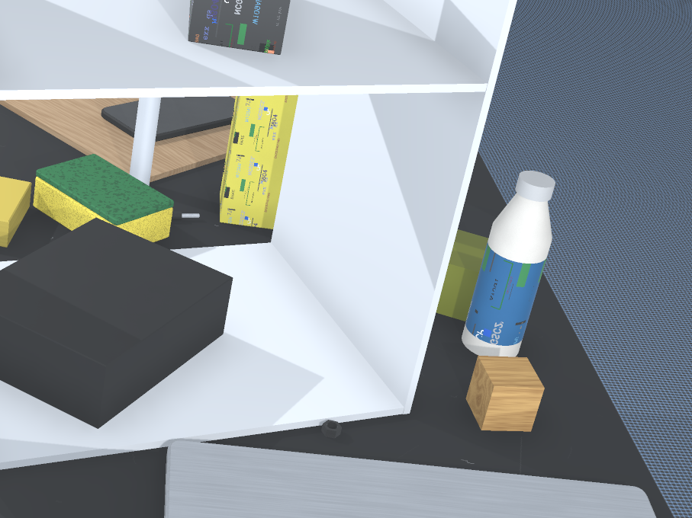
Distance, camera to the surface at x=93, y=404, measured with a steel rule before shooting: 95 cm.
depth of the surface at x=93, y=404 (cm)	95
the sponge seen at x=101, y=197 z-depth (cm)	118
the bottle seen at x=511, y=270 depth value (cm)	111
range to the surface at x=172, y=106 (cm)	143
